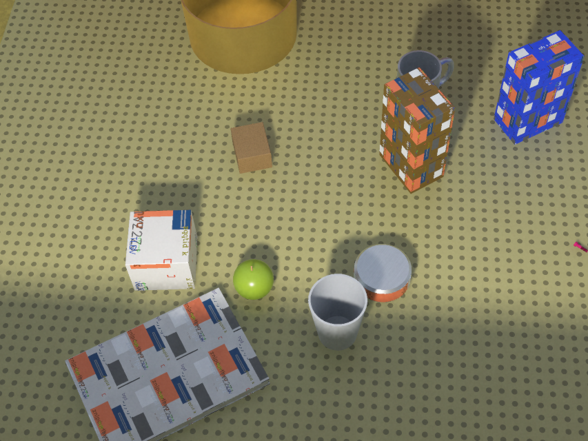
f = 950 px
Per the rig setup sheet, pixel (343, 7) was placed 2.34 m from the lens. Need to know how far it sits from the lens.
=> Depth: 2.34 m.
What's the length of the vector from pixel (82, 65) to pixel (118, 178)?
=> I get 0.35 m.
